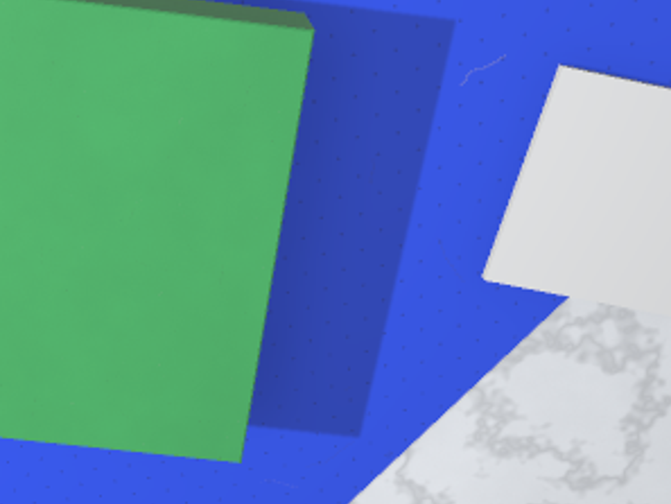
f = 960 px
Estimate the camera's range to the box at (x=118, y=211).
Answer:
377 mm
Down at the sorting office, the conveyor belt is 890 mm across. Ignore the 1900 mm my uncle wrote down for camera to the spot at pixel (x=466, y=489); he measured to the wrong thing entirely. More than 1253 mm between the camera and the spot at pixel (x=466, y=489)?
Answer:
no
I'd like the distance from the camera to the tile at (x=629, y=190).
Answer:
444 mm
